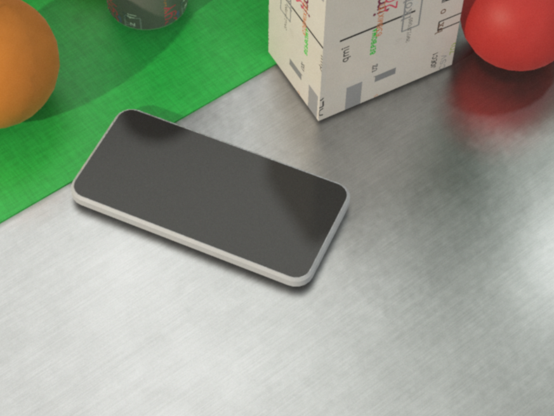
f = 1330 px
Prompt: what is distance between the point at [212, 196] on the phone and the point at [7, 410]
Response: approx. 6.7 inches

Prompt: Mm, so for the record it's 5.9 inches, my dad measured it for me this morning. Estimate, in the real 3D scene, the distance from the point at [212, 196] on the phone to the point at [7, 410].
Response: 5.9 inches

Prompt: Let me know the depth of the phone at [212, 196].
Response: approx. 26.8 inches

